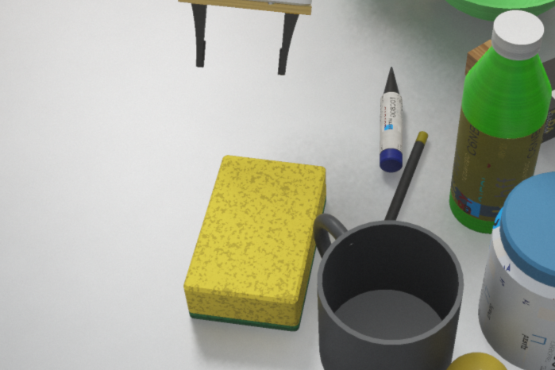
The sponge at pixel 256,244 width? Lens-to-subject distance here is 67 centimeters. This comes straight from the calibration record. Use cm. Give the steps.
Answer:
Distance = 67.0 cm (given)
Edges: (200, 230), (314, 254)
Span in pixels = √((314 − 200)² + (254 − 230)²) = 116 px
Focal length ≈ 1010 px
Real span = distance × span in pixels ÷ focal length = 67.0 × 116 ÷ 1010 = 7.7 cm
